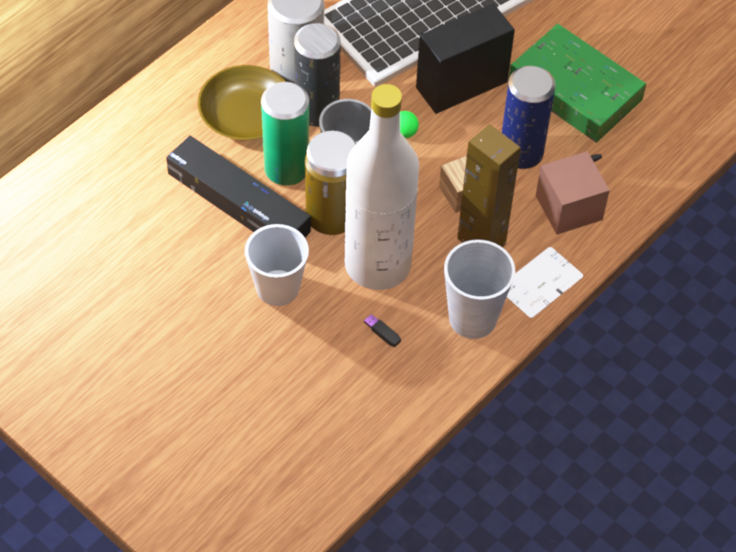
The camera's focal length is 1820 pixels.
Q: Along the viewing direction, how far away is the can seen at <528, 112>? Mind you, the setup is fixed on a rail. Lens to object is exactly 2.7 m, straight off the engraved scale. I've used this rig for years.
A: 2.7 m
